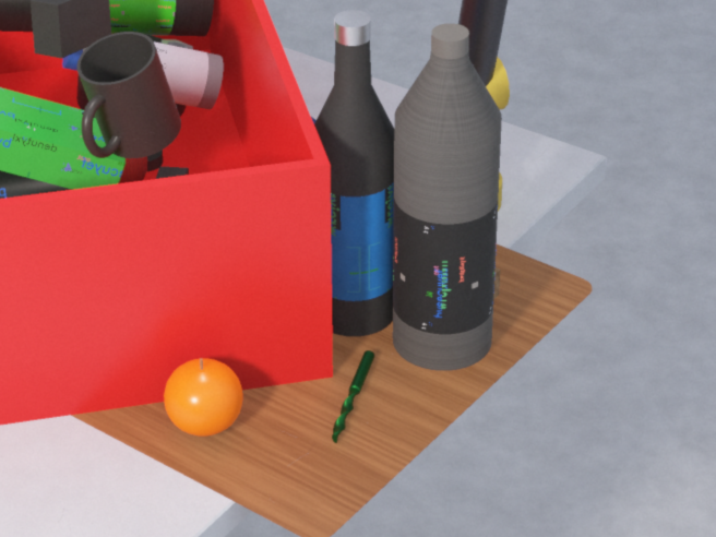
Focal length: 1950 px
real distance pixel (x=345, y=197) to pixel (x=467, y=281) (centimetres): 13
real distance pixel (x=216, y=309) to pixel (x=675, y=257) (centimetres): 182
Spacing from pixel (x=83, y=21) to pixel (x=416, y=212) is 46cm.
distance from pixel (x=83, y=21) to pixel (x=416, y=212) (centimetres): 46
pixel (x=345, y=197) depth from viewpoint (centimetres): 181
